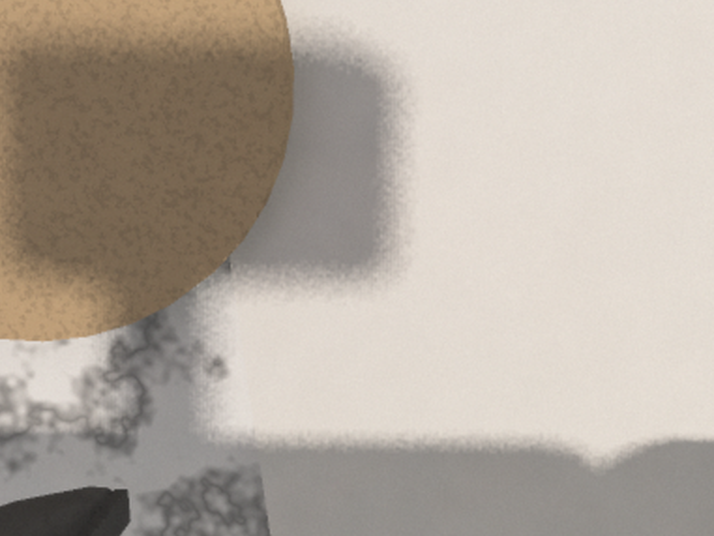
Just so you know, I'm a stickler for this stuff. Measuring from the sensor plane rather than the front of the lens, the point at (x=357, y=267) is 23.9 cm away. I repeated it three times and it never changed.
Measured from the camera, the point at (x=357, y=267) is 23.9 cm away.
